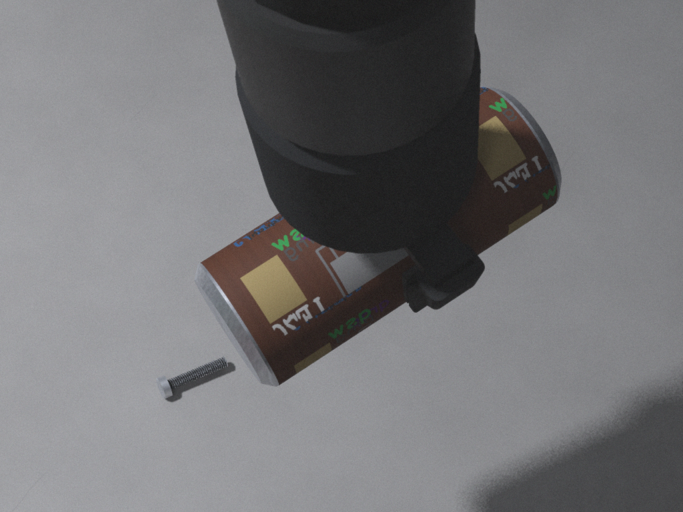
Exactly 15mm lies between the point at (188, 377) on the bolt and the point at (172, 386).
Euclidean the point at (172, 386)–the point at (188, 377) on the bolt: 15mm
